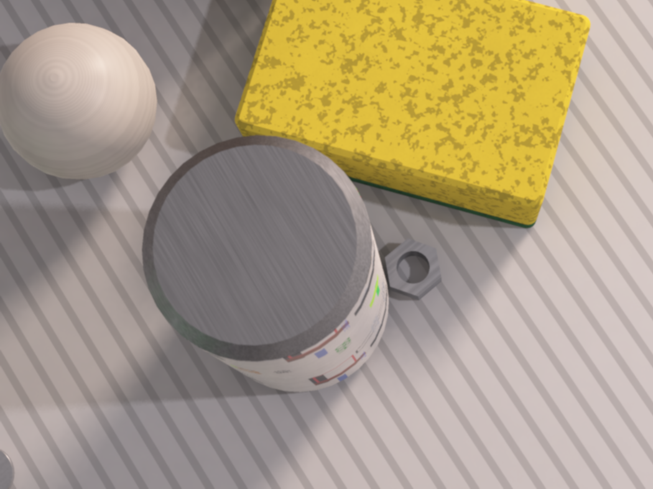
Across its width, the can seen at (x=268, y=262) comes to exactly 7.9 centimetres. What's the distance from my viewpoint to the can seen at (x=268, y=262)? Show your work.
True size ≈ 7.9 cm (your figure)
Edge pixels: (152, 297), (373, 237)
Apparent size = √((373 - 152)² + (297 - 237)²) = 229 px
Focal length ≈ 1300 px
Distance from the camera = focal length · true size / apparent size = 1300 · 7.9 / 229 = 44.8 cm
